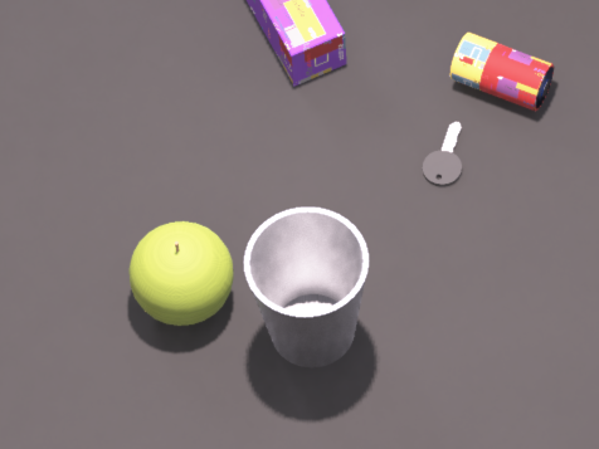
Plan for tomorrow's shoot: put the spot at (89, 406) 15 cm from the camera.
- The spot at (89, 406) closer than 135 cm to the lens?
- No
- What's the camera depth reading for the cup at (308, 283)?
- 233 cm
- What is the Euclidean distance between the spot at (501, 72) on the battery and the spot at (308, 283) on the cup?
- 19 cm
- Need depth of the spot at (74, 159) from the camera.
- 240 cm
